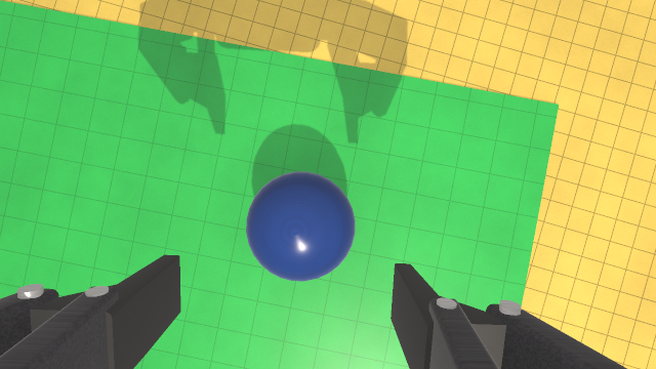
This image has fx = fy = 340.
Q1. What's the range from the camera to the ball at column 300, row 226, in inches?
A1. 6 inches

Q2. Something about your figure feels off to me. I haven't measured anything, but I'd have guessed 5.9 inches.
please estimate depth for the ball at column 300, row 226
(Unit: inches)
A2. 6 inches

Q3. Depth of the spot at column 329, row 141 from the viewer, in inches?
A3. 8.3 inches

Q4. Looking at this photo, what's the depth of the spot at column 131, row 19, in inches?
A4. 8.5 inches

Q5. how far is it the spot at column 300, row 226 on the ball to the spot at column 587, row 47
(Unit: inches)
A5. 8.1 inches

